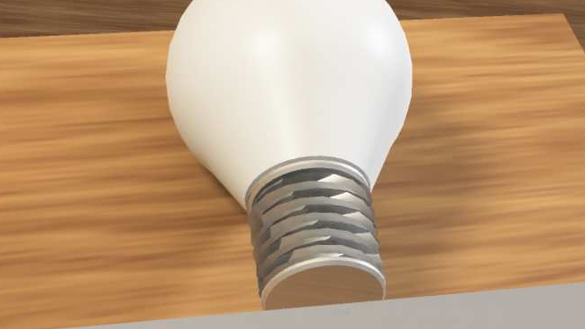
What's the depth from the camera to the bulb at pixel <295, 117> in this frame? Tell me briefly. Estimated at 28.7cm.
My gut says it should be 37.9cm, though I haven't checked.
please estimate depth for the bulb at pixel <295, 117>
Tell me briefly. About 28.7cm from the camera.
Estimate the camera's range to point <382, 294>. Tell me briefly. Somewhere near 28.3cm.
